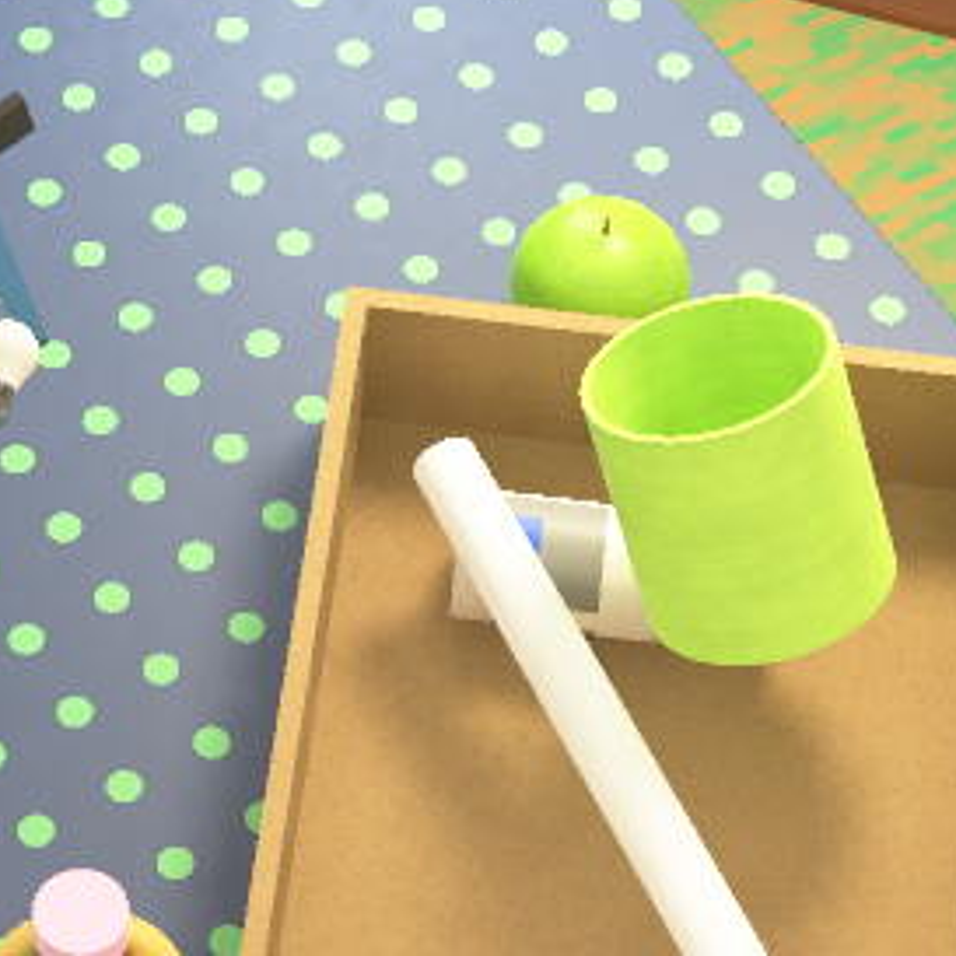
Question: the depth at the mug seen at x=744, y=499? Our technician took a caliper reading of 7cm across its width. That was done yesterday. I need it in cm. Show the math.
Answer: True size = 7.0 cm (your figure)
Edge pixels: (617, 515), (863, 444)
Size in the image = sqrt((863 - 617)^2 + (515 - 444)^2) = 256 px
Focal length: about 4340 px
Distance from the camera = focal length * true size / size in the image = 4340 * 7.0 / 256 = 118.7 cm
